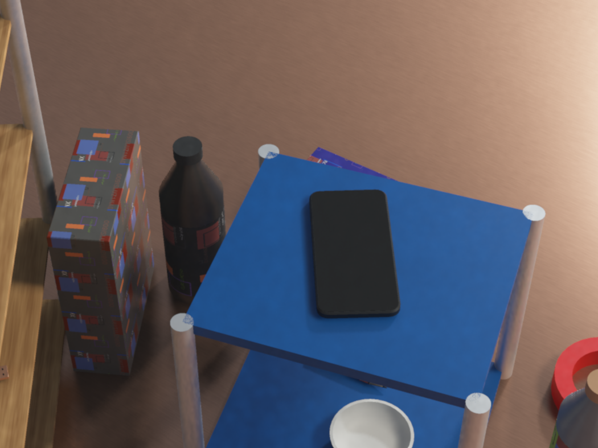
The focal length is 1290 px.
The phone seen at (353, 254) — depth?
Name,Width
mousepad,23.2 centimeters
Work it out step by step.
Real size ≈ 7.2 cm
Edge pixels: (312, 256), (393, 251)
Apparent size = √((393 − 312)² + (256 − 251)²) = 81 px
Distance from the camera = focal length × real size / apparent size = 1290 × 7.2 / 81 = 114.7 cm
